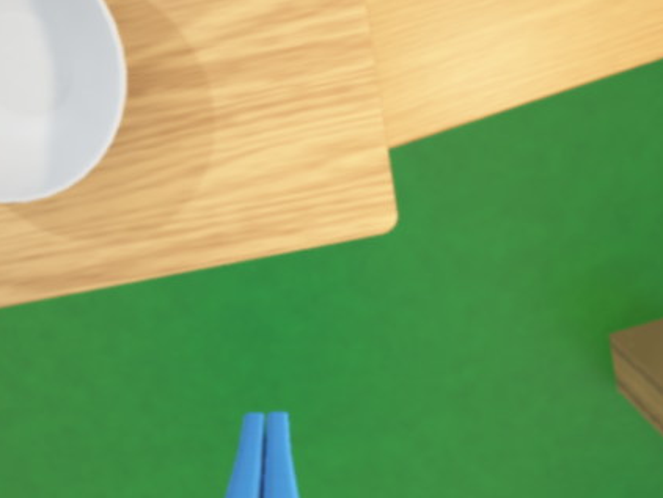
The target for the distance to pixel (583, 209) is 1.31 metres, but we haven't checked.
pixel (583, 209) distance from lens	1.44 metres
